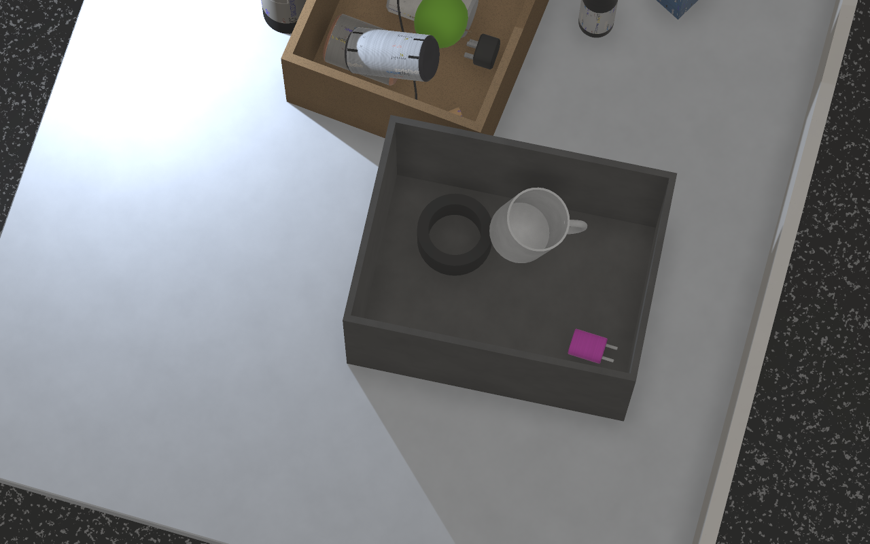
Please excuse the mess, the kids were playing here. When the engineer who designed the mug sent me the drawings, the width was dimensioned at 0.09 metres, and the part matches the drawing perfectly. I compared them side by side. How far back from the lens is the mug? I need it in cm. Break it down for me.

True size ~ 9.0 cm (from the question)
Edges: (493, 246), (564, 204)
Size in pixels = sqrt((564 - 493)**2 + (246 - 204)**2) = 82 px
Focal length ~ 2680 px
Distance from the camera = focal length * true size / size in pixels = 2680 * 9.0 / 82 = 294.1 cm
